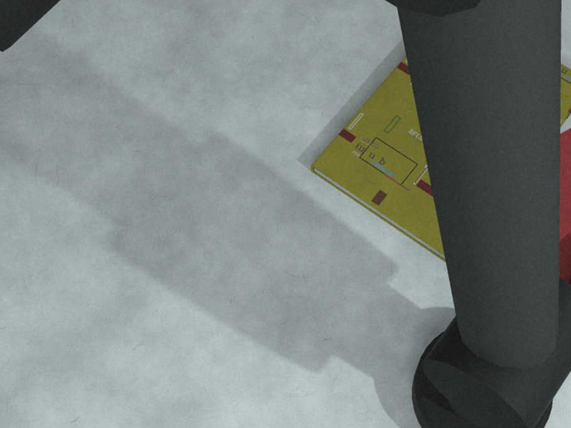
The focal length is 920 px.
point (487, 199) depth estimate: 44.5 centimeters
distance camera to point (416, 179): 86.6 centimeters
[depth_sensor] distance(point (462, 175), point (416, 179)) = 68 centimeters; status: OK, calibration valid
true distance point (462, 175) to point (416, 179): 68 centimeters
